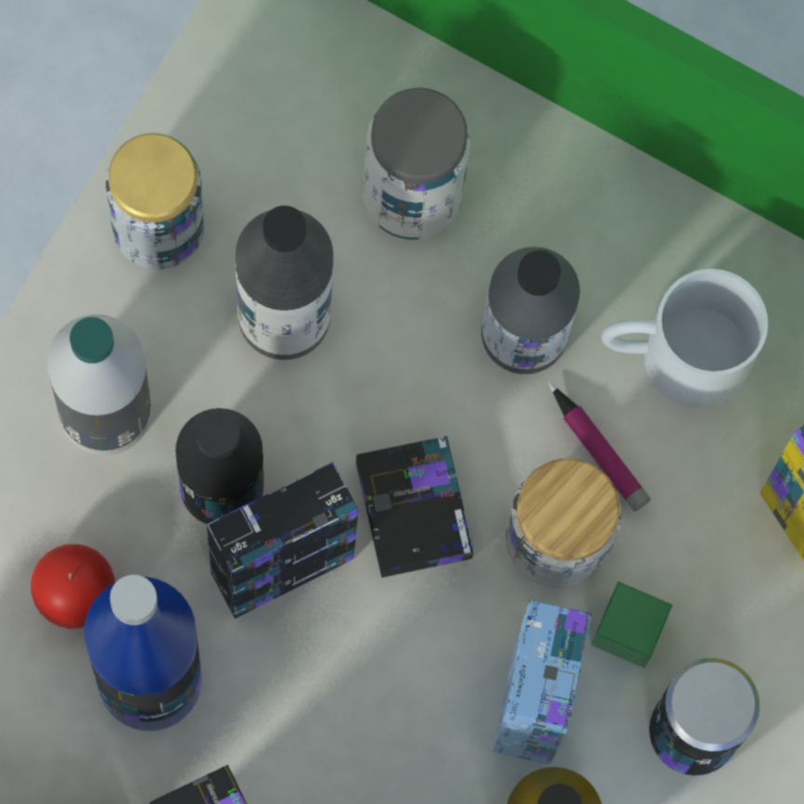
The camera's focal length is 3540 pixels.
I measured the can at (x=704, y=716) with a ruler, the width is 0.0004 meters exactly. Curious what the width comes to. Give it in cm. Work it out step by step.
0.0004 meters can't be right, so I'll go by the picture.
Depth ≈ 247.0 cm
Edges: (666, 687), (739, 745)
Apparent size = √((739 − 666)² + (745 − 687)²) = 93 px
Real size = depth × apparent size / focal length = 247.0 × 93 / 3540 = 6.5 cm
